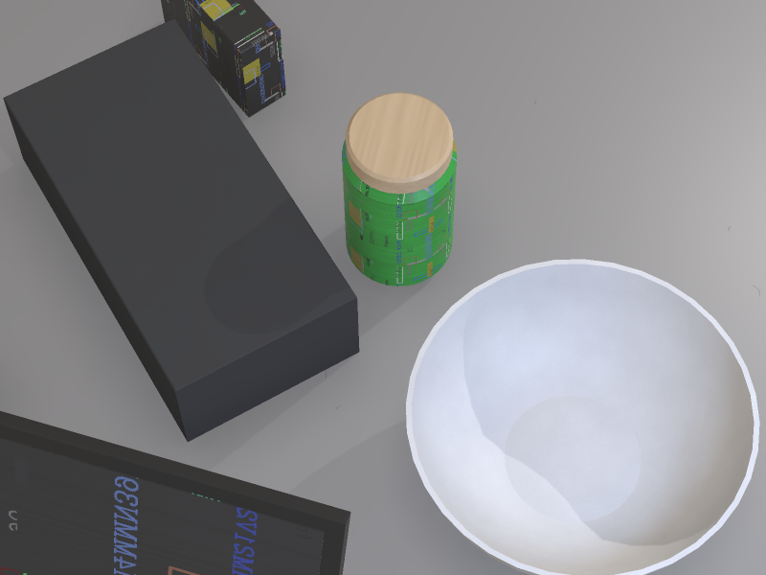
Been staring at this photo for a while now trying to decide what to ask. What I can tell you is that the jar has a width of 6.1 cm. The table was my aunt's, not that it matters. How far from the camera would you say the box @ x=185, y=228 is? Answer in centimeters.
102.9
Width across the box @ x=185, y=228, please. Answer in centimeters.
12.1
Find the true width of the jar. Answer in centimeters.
6.1
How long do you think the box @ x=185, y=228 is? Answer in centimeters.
22.6
